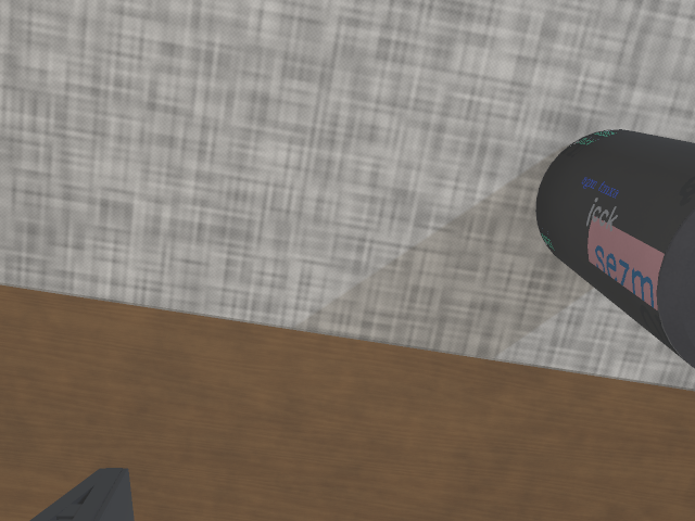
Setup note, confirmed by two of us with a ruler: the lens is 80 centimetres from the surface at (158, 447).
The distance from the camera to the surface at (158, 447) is 80 centimetres.
